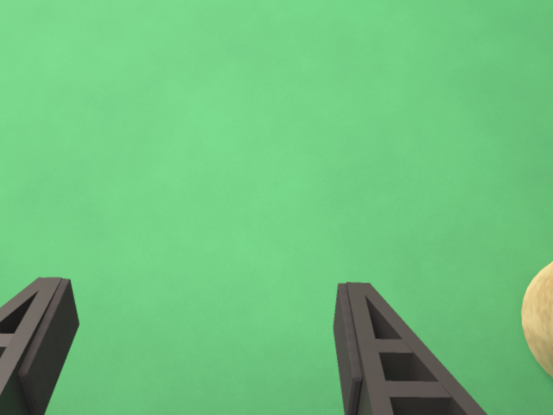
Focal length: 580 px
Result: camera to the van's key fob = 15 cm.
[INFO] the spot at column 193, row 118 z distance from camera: 22 cm
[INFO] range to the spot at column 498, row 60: 22 cm
